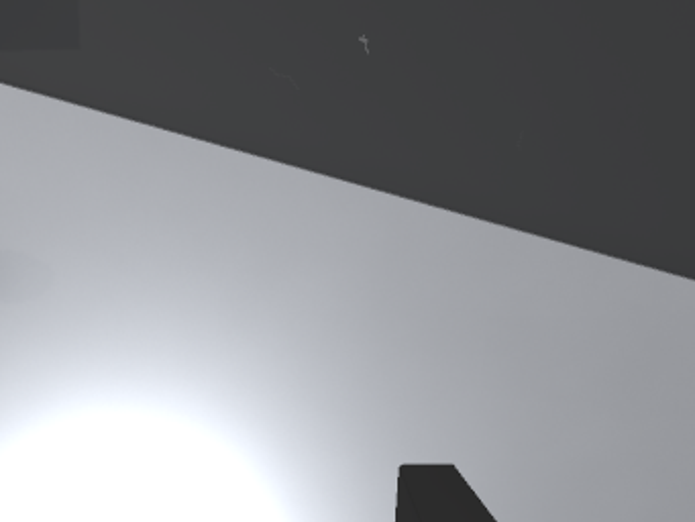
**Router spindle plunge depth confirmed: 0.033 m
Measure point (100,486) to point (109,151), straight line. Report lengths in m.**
0.082 m

